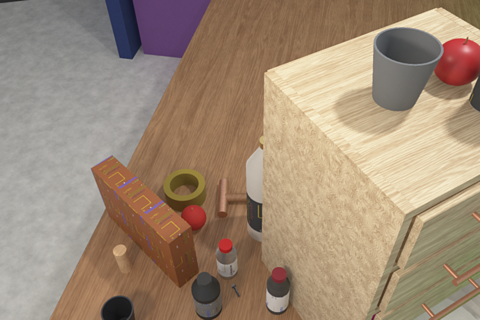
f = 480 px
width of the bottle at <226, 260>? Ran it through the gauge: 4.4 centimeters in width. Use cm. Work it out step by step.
Actual span = 4.4 cm (from the question)
There's nothing to calculate: the width is 4.4 cm.
